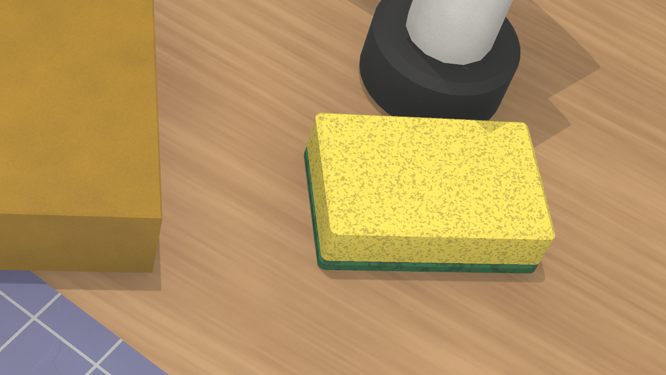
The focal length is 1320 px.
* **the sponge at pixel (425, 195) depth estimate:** 54.7 cm
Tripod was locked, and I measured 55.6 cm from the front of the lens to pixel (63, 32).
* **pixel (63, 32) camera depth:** 55.6 cm
